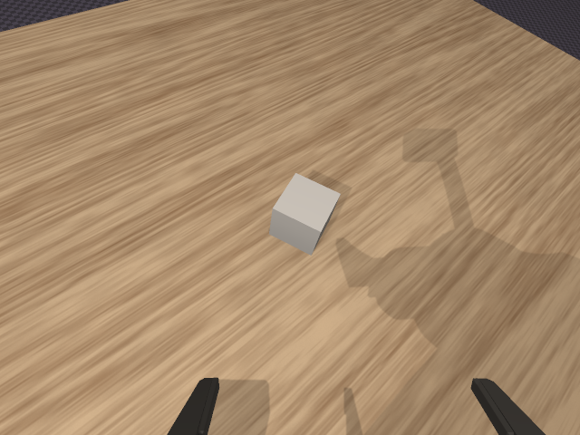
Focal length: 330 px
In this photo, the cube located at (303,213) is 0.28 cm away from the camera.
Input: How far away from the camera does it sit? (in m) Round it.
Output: It looks closer to 0.28 m, so I'd double-check that 0.28 cm.
